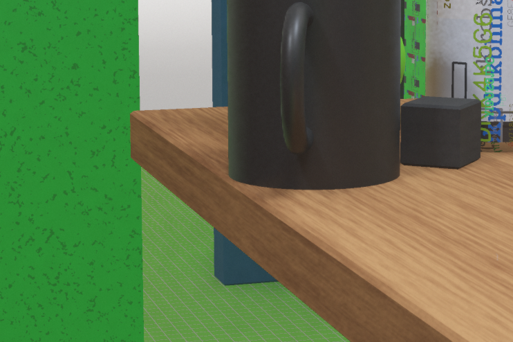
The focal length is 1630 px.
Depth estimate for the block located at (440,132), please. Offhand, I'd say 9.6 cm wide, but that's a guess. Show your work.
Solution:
True span ≈ 4.0 cm
Opposite edges: (400, 131), (480, 134)
Apparent span = √((480 - 400)² + (134 - 131)²) = 80 px
Distance = focal length × true span / apparent span = 1630 × 4.0 / 80 = 81.5 cm
